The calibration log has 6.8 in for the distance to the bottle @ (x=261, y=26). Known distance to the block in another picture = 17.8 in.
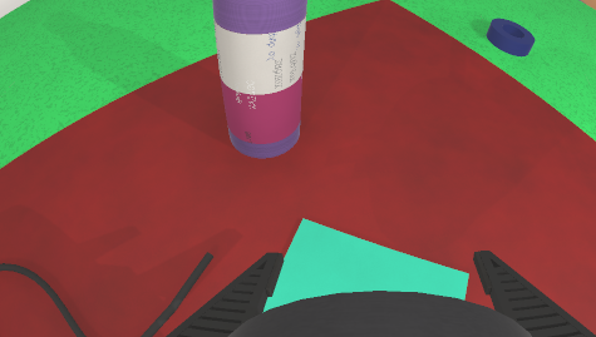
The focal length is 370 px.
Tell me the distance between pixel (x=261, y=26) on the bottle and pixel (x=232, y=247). 4.8 in.
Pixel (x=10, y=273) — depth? 7.5 in.
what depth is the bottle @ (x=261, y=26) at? 6.8 in.
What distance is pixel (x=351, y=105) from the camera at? 11.3 in.
